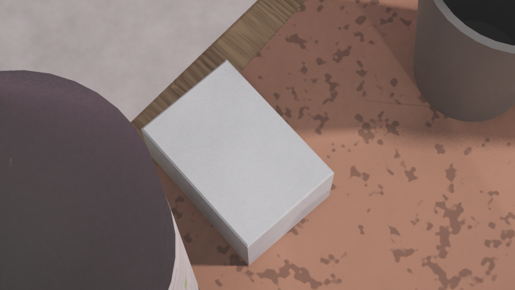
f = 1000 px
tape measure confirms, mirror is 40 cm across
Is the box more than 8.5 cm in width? no
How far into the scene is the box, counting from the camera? 40.1 cm
